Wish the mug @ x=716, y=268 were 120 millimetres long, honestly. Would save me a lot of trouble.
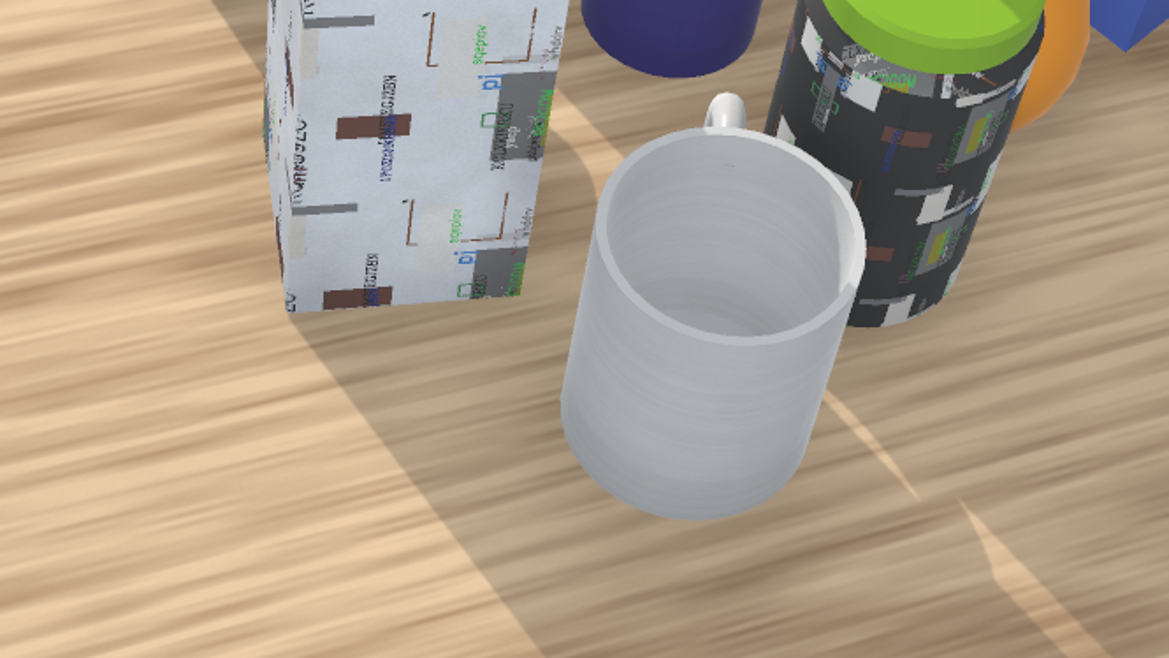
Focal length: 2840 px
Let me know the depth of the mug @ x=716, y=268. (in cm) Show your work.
Actual size: about 11.6 cm
Opposite edges: (643, 509), (763, 133)
Size in the image = sqrt((763 - 643)^2 + (509 - 133)^2) = 395 px
Depth = focal length * actual size / size in the image = 2840 * 11.6 / 395 = 83.4 cm
